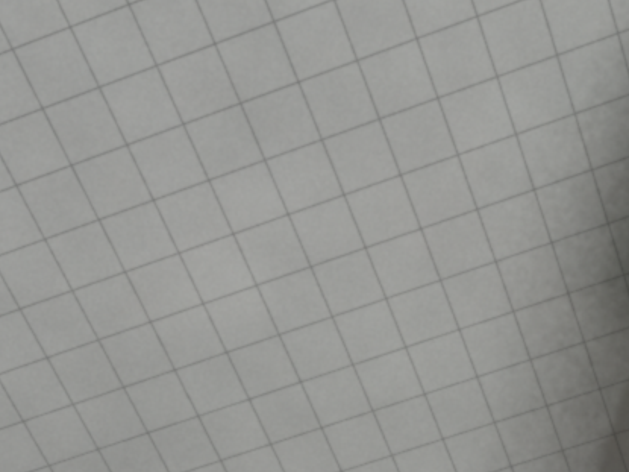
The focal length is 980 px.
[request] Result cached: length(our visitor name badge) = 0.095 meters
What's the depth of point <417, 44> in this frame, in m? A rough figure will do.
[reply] 0.18
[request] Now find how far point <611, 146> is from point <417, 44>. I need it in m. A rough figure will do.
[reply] 0.04
